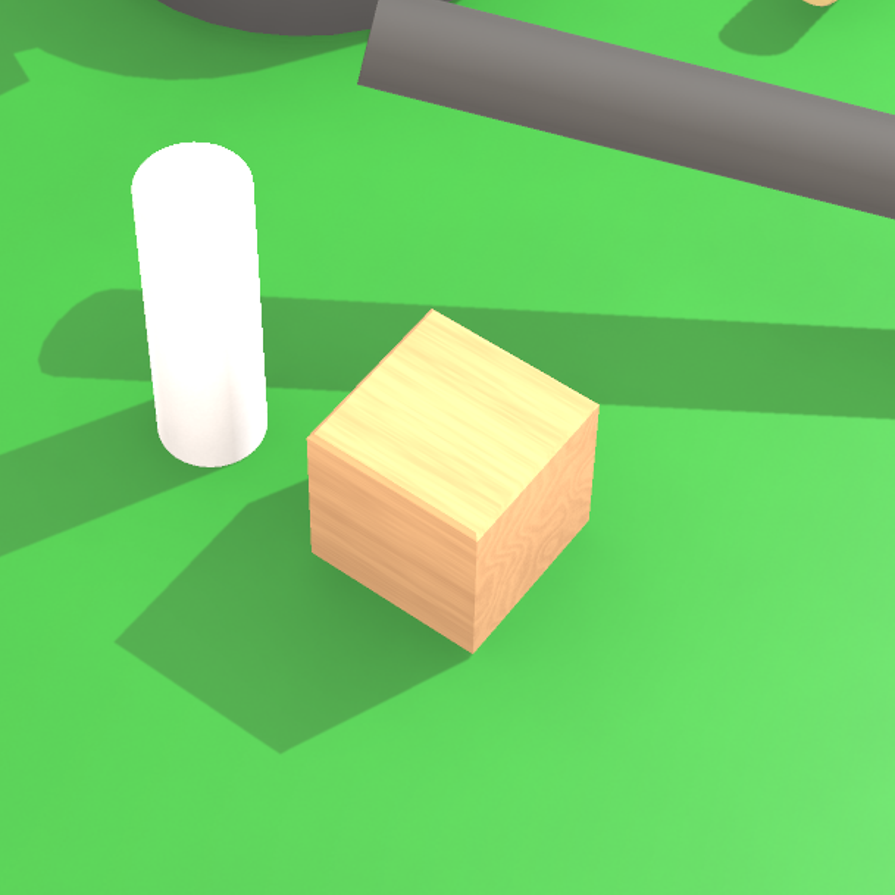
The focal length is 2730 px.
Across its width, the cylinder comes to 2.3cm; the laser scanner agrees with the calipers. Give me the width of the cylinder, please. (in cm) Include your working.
Actual span = 2.3 cm (your figure)
There's nothing to calculate: the width is 2.3 cm.
